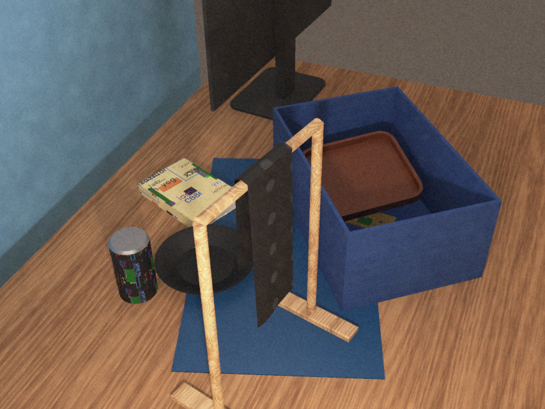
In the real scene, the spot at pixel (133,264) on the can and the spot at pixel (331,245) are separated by 0.32 metres, point to point.
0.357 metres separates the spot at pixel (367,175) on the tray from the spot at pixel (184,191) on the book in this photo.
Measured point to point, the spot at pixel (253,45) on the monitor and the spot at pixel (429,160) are 0.466 metres apart.
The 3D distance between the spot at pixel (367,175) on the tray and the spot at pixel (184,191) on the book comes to 0.357 metres.
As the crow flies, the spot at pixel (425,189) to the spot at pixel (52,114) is 0.773 metres.
